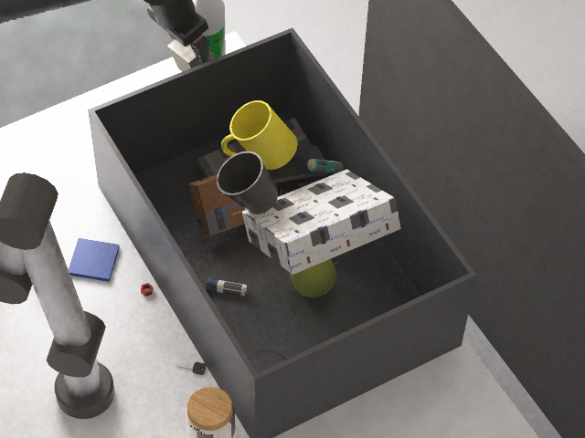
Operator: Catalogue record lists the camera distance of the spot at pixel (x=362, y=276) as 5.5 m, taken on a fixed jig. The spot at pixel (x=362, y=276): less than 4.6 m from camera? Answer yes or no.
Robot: no
